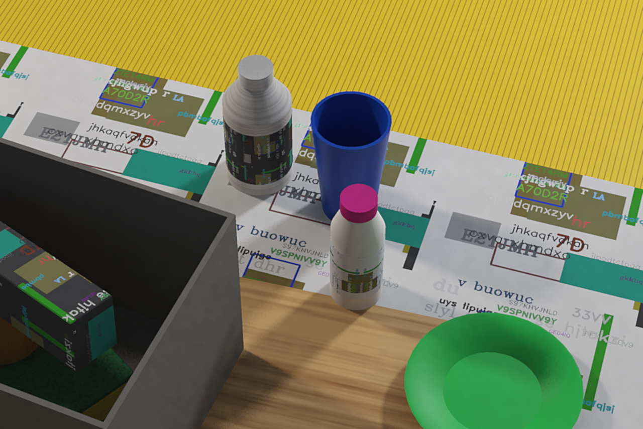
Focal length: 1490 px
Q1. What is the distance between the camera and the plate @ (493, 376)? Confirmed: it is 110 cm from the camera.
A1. 110 cm

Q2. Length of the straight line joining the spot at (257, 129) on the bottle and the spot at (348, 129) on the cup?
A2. 7.5 cm

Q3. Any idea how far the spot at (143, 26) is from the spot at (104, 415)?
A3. 117.6 cm

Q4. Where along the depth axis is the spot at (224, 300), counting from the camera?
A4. 103.6 cm

